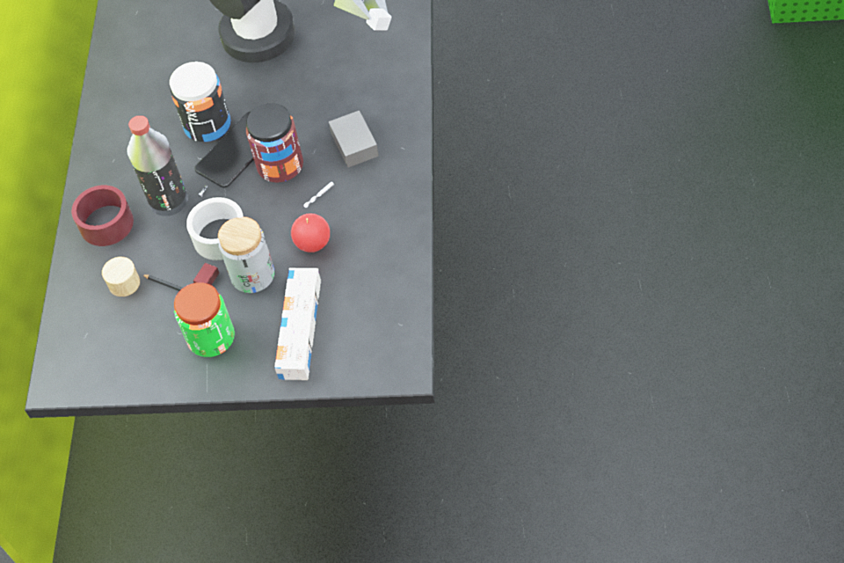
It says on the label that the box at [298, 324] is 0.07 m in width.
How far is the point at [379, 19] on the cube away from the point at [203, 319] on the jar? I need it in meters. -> Roughly 0.76 m
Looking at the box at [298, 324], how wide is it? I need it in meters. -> 0.07 m
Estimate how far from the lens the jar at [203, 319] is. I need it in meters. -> Roughly 2.82 m
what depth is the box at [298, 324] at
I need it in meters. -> Roughly 2.91 m
